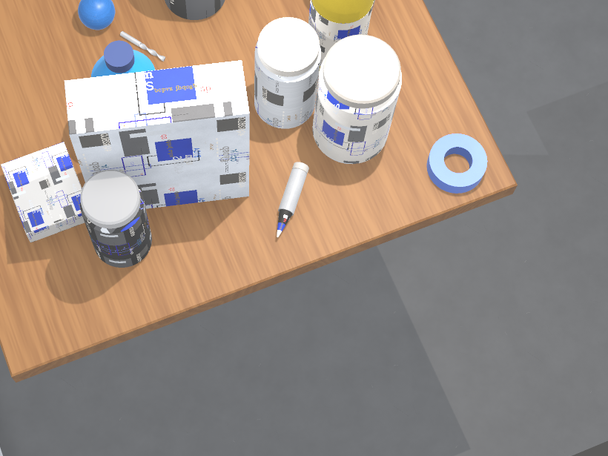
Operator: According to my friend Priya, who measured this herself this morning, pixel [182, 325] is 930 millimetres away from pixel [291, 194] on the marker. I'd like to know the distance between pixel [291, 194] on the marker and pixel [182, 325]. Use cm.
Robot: 93
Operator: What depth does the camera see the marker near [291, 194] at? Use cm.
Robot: 135.3
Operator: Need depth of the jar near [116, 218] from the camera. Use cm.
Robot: 120.3
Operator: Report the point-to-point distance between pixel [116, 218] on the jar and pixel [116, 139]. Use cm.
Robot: 8.5
